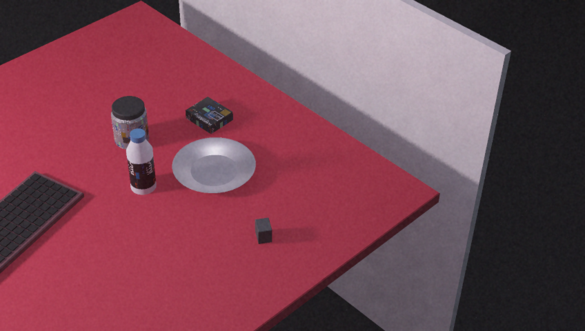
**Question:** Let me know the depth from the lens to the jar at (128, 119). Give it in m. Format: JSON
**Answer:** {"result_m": 2.02}

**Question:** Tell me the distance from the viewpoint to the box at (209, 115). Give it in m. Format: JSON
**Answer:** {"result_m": 2.13}

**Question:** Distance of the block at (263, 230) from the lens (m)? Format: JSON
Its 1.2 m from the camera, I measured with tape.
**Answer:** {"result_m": 1.2}

